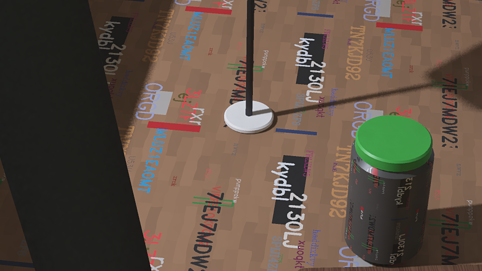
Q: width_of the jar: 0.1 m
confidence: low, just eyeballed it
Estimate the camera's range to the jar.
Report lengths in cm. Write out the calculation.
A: Physical size ≈ 8.6 cm
Opposite edges: (348, 186), (429, 193)
Apparent size = √((429 - 348)² + (193 - 186)²) = 81 px
Focal length ≈ 1210 px
Depth = focal length × physical size / apparent size = 1210 × 8.6 / 81 = 128.5 cm
